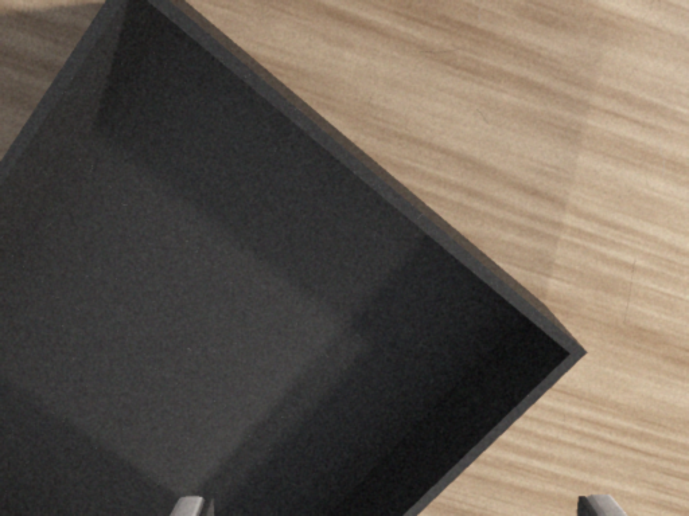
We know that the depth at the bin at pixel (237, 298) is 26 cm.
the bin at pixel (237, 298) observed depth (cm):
26
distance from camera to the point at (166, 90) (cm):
24
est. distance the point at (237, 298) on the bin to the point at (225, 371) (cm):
4
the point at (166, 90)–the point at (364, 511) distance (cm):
20
